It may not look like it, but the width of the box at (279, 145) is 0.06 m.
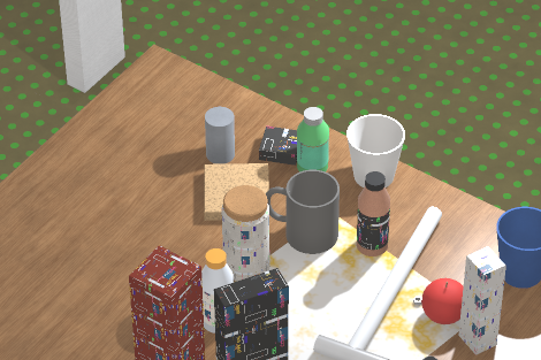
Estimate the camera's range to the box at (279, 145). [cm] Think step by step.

True size = 6.0 cm (as stated)
Edges: (261, 142), (296, 147)
Size in the image = √((296 - 261)² + (147 - 142)²) = 35 px
Focal length ≈ 2130 px
Depth = focal length · true size / size in the image = 2130 · 6.0 / 35 = 365.1 cm
